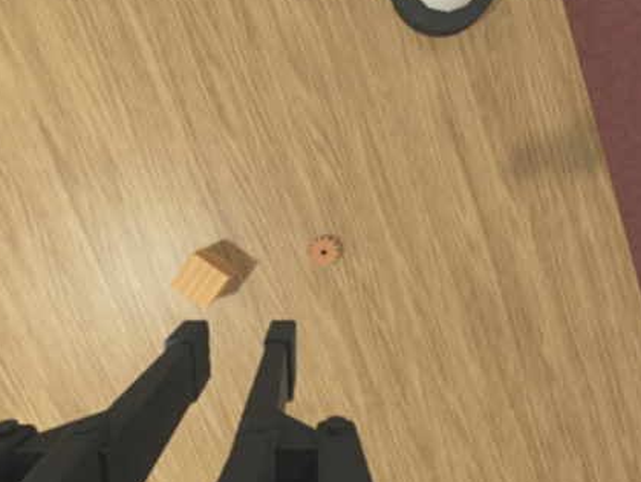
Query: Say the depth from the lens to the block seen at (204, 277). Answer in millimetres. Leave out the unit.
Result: 356
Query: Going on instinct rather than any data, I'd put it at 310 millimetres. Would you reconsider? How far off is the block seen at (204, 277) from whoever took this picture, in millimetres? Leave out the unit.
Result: 356
